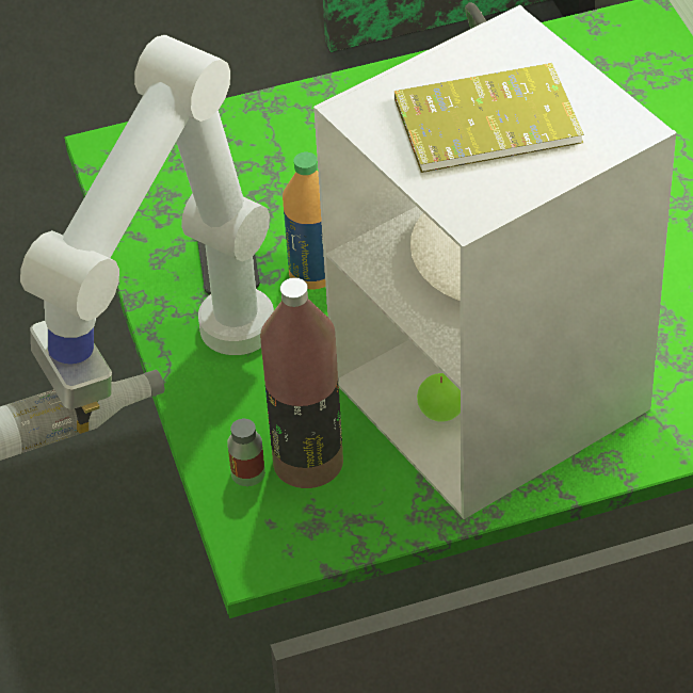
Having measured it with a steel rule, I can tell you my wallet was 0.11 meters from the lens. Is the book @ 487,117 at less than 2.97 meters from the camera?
Yes.

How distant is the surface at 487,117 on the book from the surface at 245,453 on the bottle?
0.53 meters.

